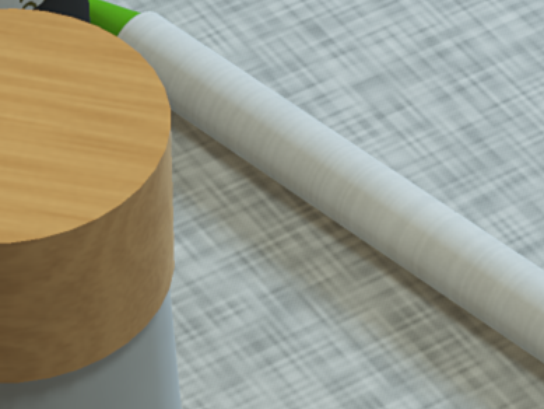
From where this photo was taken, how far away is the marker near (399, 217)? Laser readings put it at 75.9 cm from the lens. 75.9 cm
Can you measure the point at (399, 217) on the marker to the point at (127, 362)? 37.1 cm
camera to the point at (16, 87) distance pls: 38.6 cm
